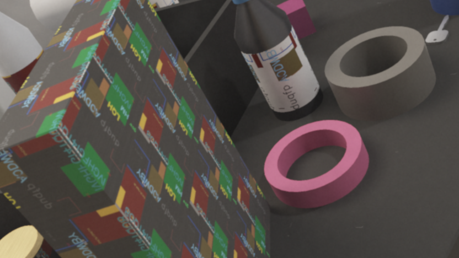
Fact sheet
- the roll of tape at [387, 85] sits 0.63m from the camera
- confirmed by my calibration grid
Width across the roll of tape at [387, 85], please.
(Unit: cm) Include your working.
Depth = 63.0 cm, as given
Edges: (332, 90), (430, 57)
Size in pixels = sqrt((430 - 332)^2 + (90 - 57)^2) = 103 px
Focal length: about 580 px
True size = depth * size in pixels / focal length = 63.0 * 103 / 580 = 11.2 cm
